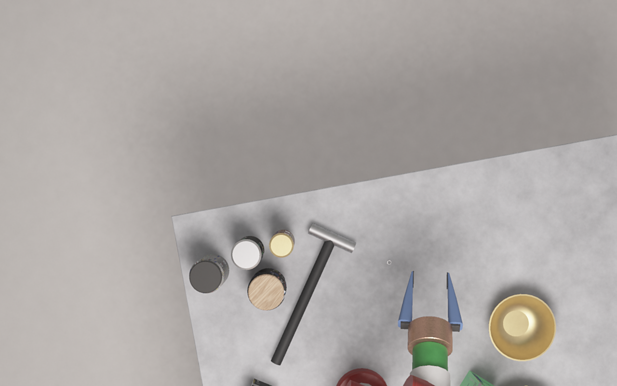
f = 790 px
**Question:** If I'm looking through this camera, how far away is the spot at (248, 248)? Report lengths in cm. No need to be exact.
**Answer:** 170 cm

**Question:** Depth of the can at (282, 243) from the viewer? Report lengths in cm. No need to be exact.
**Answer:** 168 cm

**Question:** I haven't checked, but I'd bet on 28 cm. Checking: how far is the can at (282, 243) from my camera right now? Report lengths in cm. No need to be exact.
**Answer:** 168 cm

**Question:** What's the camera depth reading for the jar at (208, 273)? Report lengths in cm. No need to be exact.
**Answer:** 168 cm

